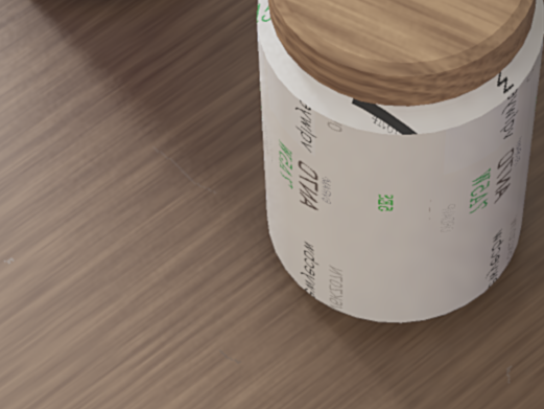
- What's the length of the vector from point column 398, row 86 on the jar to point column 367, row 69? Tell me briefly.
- Approximately 0.8 centimeters.
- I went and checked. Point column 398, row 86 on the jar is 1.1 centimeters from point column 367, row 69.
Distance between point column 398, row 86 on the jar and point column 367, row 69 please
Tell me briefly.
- 1.1 centimeters, as you mentioned.
